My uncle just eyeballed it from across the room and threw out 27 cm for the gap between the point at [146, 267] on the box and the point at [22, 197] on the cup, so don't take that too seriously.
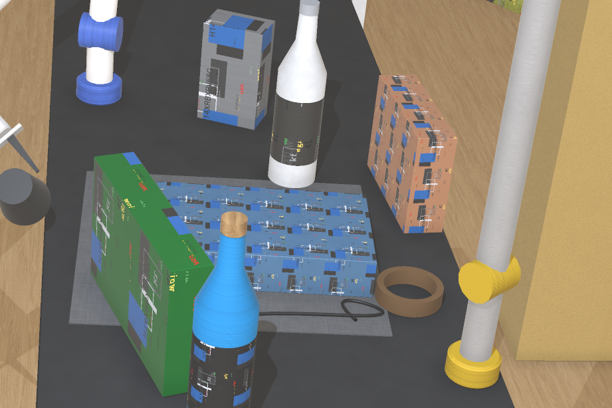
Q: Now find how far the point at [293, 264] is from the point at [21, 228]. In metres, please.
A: roughly 1.87 m
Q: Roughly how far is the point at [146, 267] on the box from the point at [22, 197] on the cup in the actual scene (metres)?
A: roughly 0.29 m
